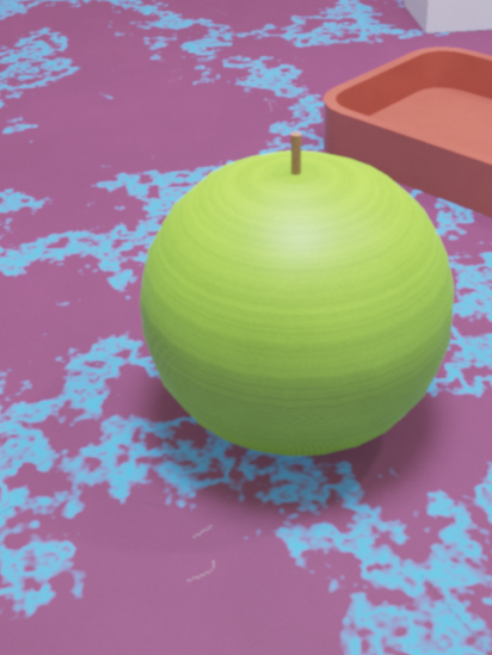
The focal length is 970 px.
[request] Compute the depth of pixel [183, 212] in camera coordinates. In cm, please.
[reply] 23 cm
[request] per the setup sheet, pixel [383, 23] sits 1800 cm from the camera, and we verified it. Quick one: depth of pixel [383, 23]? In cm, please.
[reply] About 52.8 cm, going by the photo. Is 1800 cm a typo?
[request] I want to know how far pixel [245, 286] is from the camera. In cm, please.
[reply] 21.1 cm
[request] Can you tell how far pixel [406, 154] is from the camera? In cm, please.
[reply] 36.5 cm
